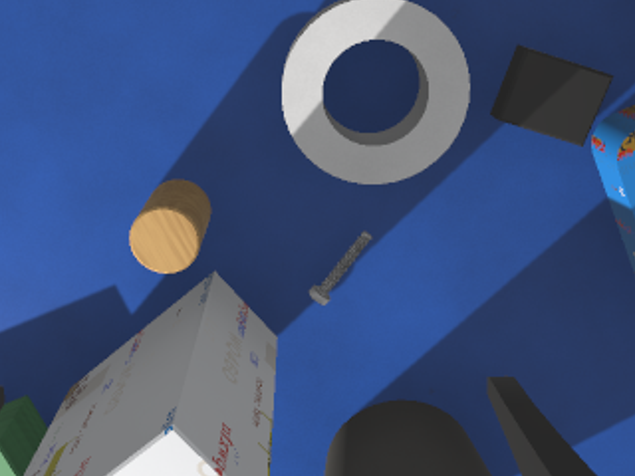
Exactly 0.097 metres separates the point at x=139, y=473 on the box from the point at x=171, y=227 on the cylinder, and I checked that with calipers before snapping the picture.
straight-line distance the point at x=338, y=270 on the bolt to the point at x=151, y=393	0.105 metres
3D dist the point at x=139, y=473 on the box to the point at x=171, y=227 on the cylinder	0.097 metres
